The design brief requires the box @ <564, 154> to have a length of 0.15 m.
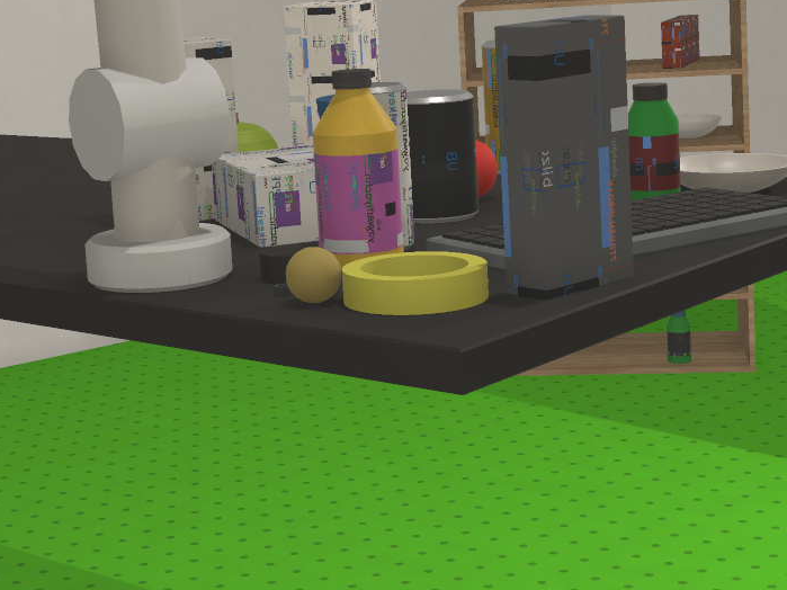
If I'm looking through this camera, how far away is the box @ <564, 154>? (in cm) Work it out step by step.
Physical span ~ 19.1 cm
Opposite edges: (559, 18), (571, 292)
Apparent span = sqrt((571 - 559)**2 + (292 - 18)**2) = 274 px
Focal length ~ 1820 px
Depth = focal length * physical span / apparent span = 1820 * 19.1 / 274 = 126.9 cm
